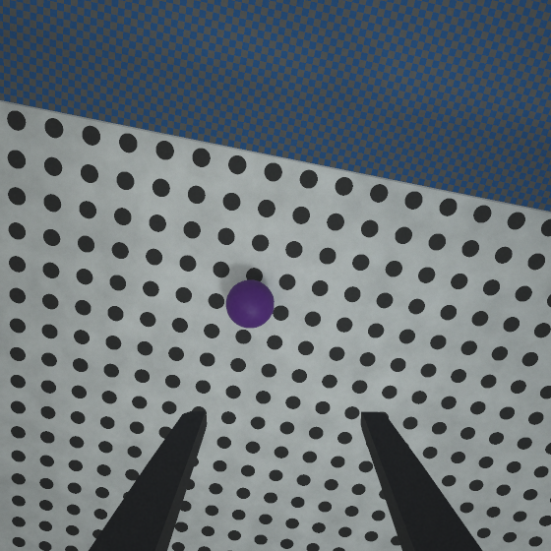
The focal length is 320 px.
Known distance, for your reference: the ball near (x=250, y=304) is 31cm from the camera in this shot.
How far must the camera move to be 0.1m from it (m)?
0.21
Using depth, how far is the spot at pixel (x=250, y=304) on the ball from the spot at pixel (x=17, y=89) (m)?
1.231
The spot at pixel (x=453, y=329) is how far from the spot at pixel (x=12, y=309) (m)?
0.511
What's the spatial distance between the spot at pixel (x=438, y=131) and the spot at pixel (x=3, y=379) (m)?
1.224
